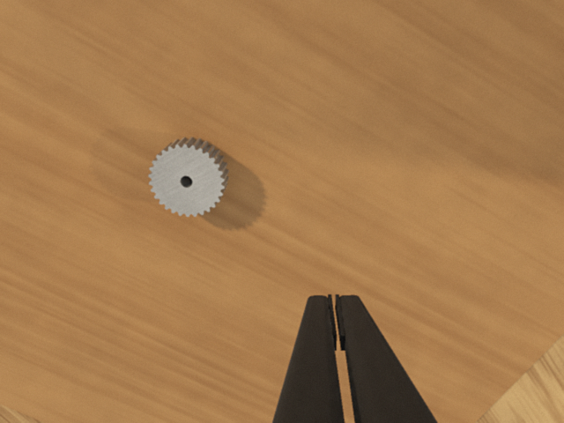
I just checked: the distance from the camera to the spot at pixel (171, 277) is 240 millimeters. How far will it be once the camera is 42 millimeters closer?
198 millimeters.

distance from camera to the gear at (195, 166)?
202 millimeters.

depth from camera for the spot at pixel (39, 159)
218 millimeters.

